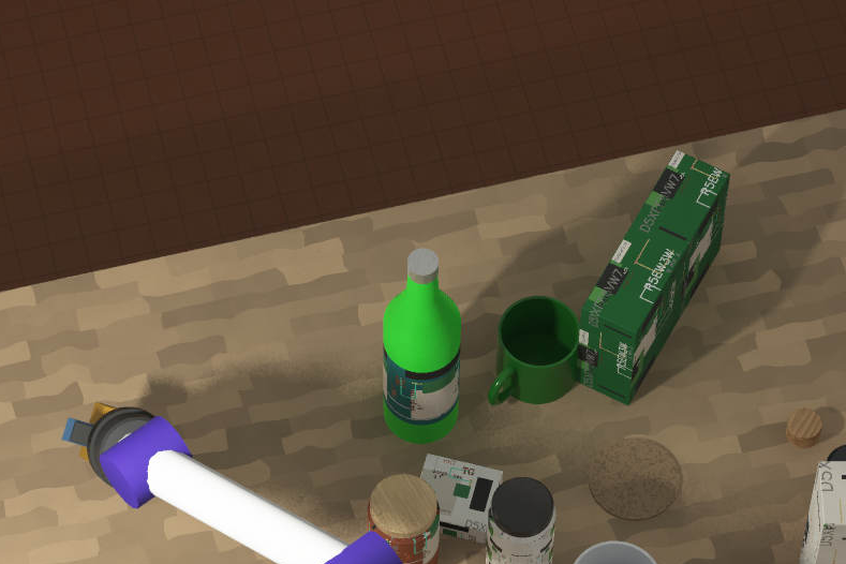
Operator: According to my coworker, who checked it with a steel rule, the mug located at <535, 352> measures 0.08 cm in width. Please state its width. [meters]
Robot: Roughly 0.08 m. The 0.08 cm figure must have the wrong number or unit.
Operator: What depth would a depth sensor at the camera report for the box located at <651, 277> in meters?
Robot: Approx. 4.06 m.
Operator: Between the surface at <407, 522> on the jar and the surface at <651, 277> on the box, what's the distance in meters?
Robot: Approx. 0.35 m.
